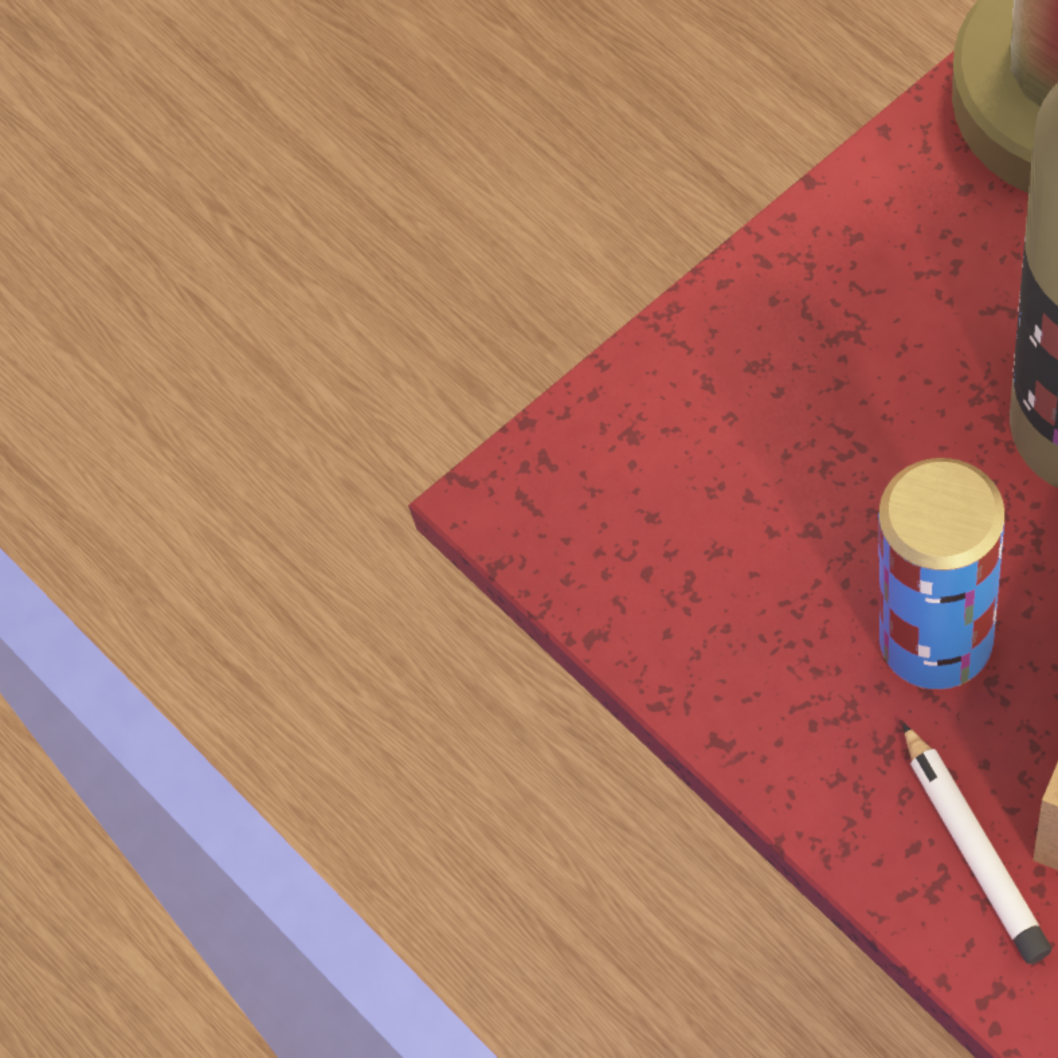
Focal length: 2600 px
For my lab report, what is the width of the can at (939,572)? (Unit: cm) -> 5.1
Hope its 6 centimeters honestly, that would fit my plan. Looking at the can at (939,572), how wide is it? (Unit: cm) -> 5.1
